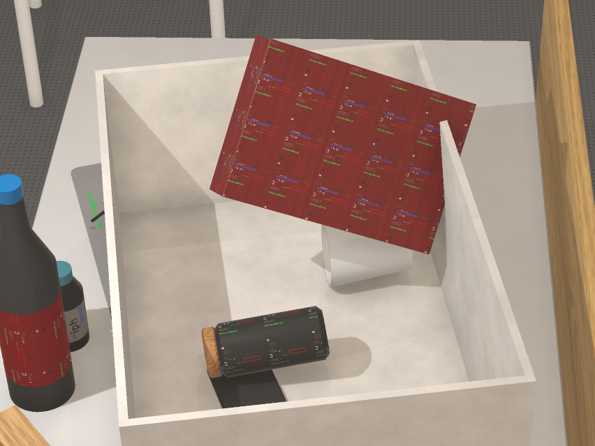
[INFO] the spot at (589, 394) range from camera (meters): 1.78
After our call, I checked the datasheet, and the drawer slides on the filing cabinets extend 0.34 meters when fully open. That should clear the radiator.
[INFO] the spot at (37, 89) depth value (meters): 3.37
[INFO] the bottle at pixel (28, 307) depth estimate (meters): 1.79
